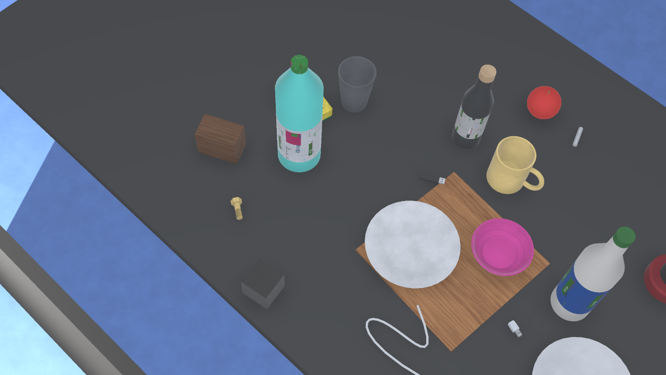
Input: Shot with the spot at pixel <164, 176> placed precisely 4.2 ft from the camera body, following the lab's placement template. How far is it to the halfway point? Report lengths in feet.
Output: That would be 2.1 ft.
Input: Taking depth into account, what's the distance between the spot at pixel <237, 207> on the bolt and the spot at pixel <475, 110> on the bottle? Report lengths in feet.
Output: 1.3 ft
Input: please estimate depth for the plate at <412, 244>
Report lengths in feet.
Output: The camera is 4.1 ft from the plate at <412, 244>.
